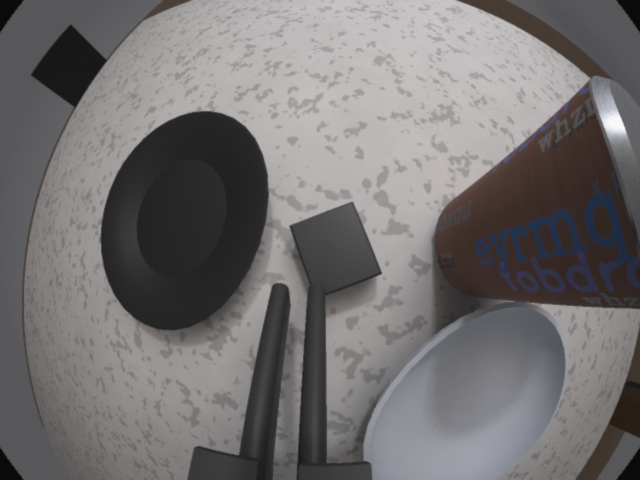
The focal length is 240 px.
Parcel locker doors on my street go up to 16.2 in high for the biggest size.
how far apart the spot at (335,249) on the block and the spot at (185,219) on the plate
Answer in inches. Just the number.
4.2
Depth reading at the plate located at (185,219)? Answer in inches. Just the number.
5.8
